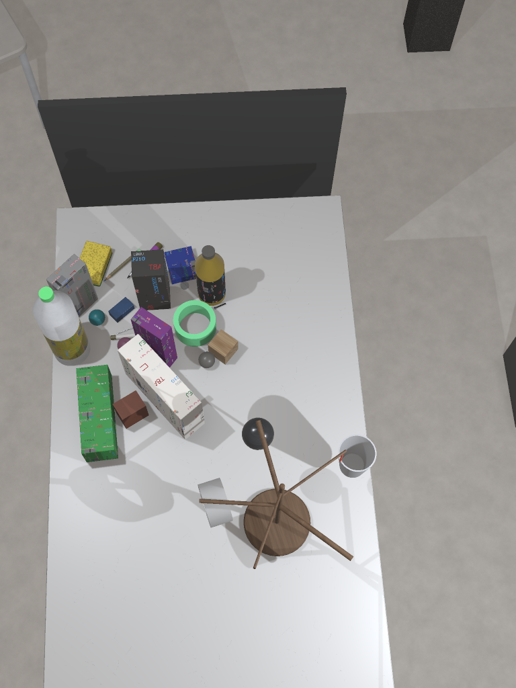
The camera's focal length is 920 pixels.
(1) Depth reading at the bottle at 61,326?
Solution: 199 centimetres
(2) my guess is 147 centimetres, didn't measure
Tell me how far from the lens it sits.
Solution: 199 centimetres
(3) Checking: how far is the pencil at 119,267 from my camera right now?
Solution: 229 centimetres
